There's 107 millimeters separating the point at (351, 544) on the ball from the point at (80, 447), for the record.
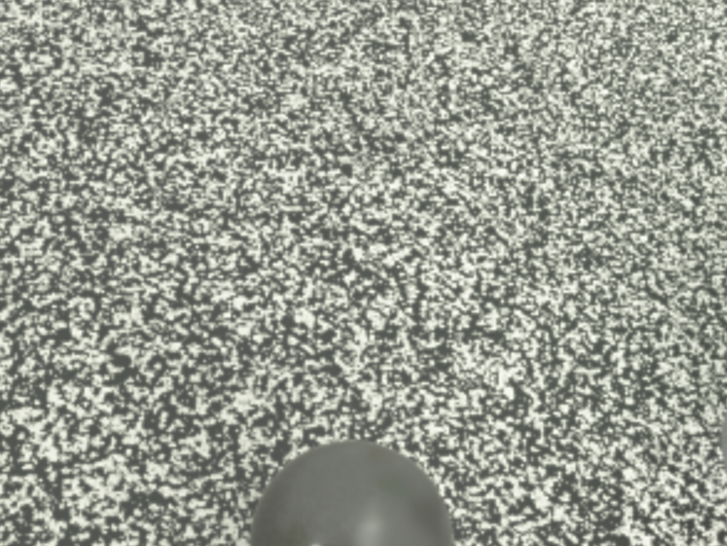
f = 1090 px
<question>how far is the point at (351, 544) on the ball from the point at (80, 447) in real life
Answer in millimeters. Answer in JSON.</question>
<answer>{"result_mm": 107}</answer>
